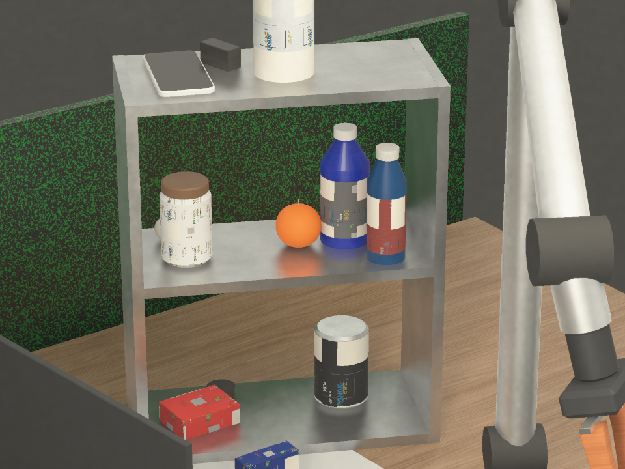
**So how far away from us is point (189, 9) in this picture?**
716 cm or so.

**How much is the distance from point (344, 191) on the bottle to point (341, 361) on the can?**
I'd say 25 cm.

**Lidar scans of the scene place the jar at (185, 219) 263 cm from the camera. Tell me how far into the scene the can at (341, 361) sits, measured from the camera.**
Depth: 279 cm.

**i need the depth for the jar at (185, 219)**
The depth is 263 cm.

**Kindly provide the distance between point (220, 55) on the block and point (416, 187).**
It comes to 32 cm.

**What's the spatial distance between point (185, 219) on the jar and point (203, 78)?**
Straight line: 19 cm.

